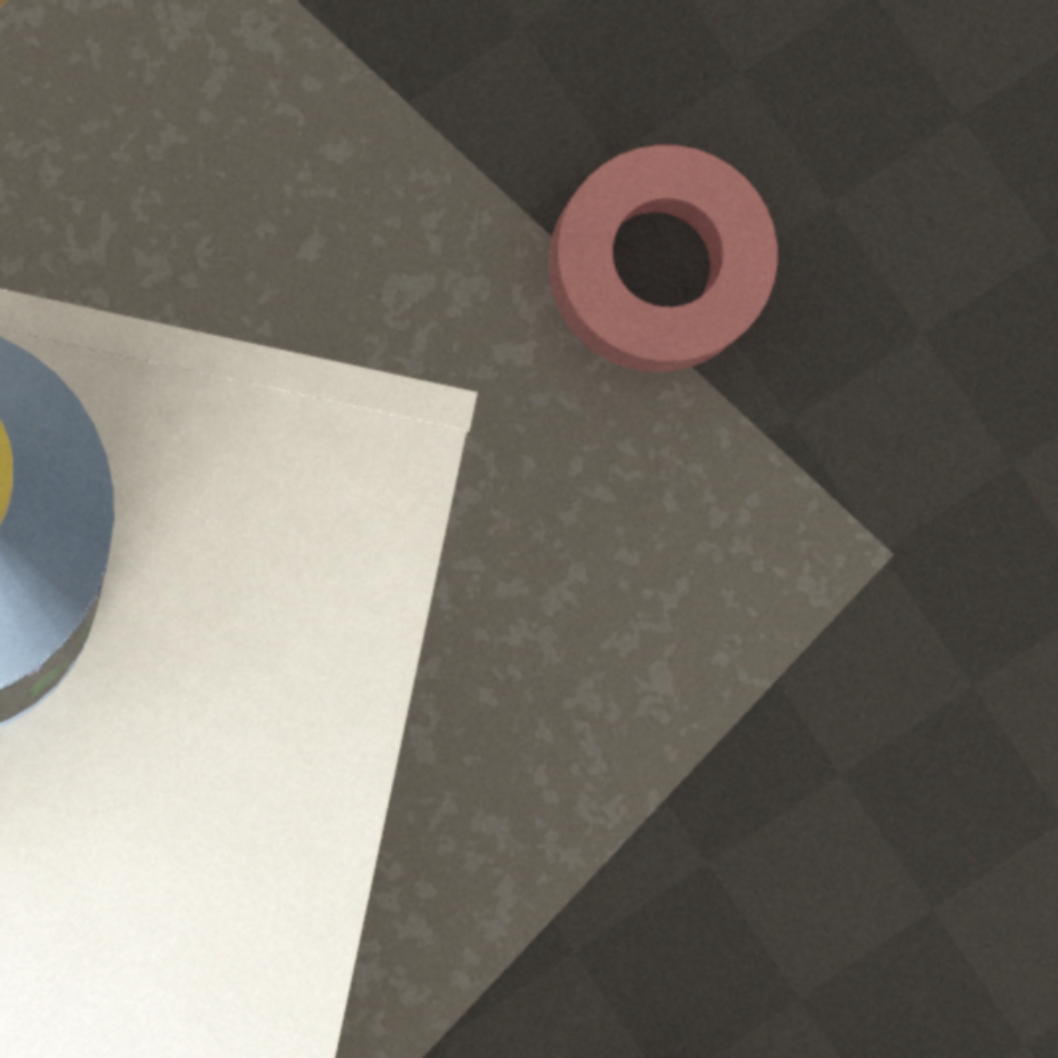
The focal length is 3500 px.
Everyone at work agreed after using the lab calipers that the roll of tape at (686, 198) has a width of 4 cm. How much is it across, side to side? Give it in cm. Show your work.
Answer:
Real size = 4.0 cm (from the question)
No estimate is needed, so the answer is 4.0 cm.
